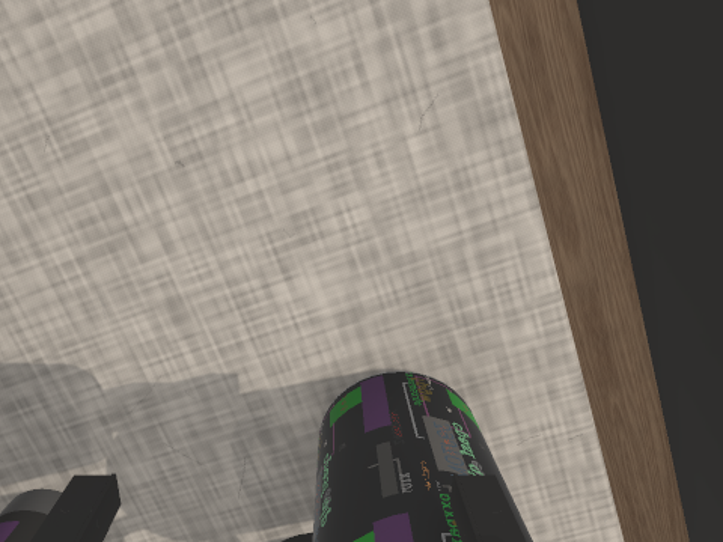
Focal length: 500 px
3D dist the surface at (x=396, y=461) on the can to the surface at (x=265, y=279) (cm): 9.4
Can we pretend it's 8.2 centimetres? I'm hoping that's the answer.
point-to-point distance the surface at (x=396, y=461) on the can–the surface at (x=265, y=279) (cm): 9.4
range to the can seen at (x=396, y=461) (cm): 16.7
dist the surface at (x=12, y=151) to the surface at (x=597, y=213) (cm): 91.3
